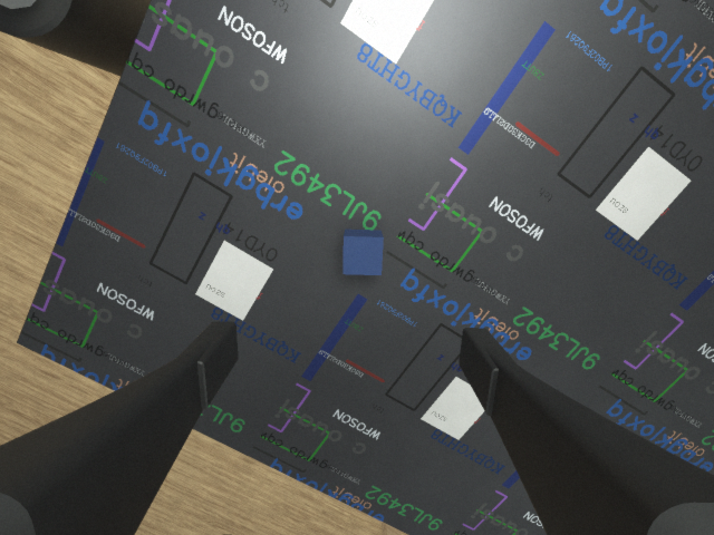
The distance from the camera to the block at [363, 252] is 28.1 centimetres.
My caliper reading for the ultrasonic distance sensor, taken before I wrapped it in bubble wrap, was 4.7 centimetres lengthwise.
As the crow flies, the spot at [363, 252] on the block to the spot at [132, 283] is 22.5 centimetres.
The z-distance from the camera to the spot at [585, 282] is 32.1 centimetres.
